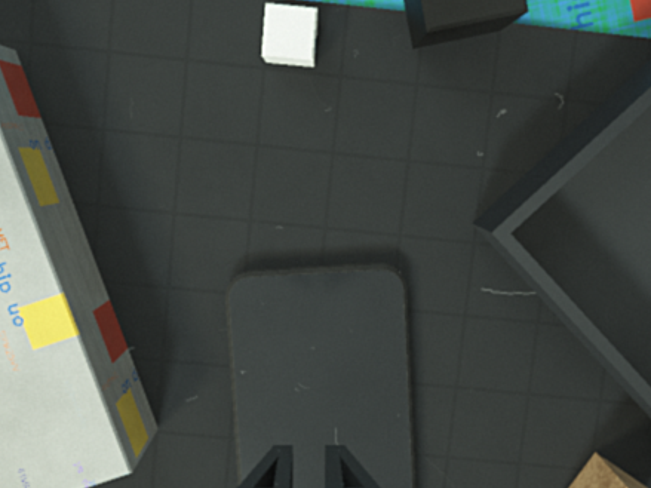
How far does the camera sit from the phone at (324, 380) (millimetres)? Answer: It's about 252 mm away.
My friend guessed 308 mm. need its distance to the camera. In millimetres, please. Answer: 252 mm from the camera.
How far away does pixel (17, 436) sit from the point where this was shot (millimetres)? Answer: Estimated at 225 mm.
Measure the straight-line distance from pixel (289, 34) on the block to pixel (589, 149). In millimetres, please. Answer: roughly 119 mm
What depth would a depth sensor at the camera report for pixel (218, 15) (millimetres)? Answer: I'd say 237 mm.
